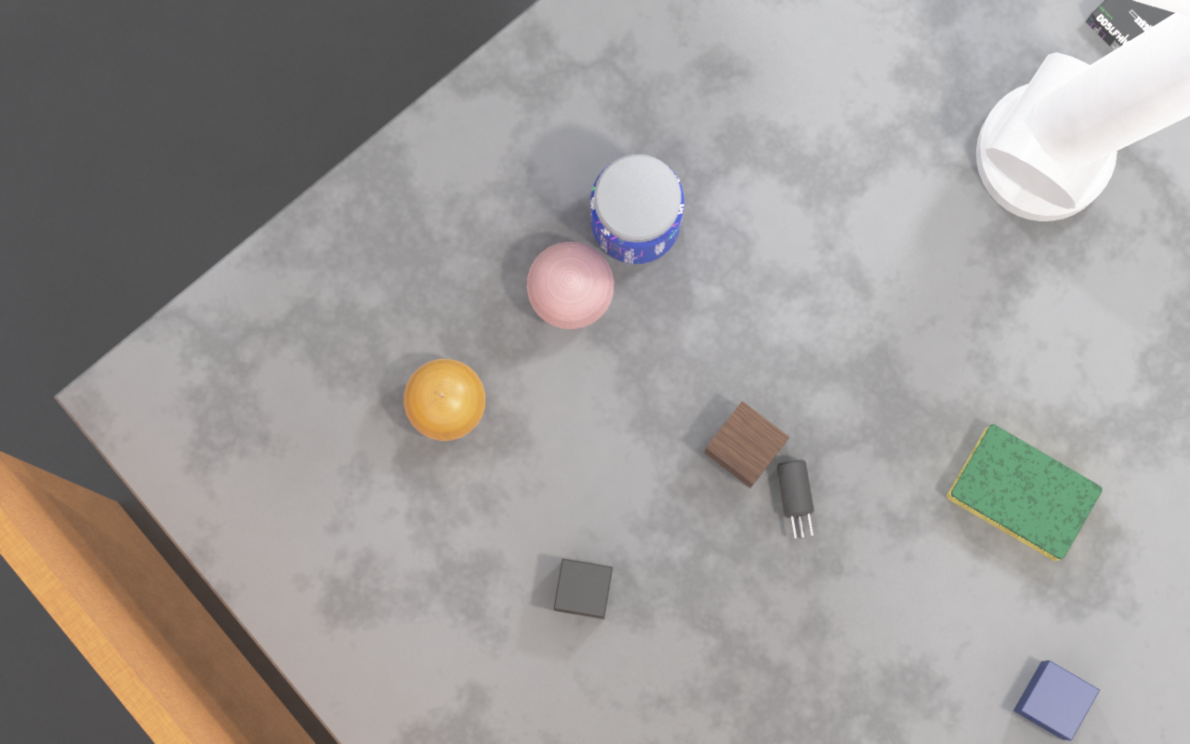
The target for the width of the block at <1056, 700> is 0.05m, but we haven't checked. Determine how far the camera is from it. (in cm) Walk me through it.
Physical span: about 4.8 cm
Edges: (1029, 684), (1084, 716)
Apparent span = sqrt((1084 - 1029)^2 + (716 - 684)^2) = 64 px
Focal length: about 3040 px
Depth = focal length * physical span / apparent span = 3040 * 4.8 / 64 = 228.0 cm
